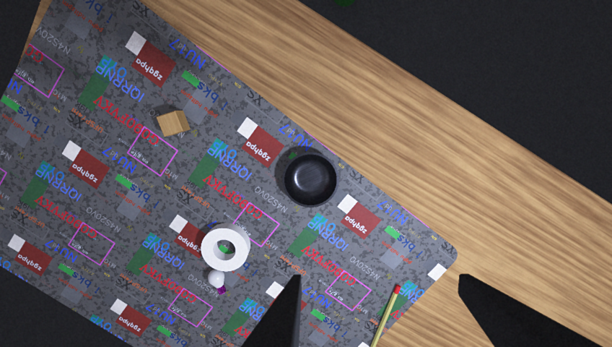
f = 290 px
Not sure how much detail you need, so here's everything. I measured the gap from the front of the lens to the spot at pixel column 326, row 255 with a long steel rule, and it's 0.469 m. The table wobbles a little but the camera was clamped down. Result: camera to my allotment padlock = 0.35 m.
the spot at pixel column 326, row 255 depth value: 0.469 m
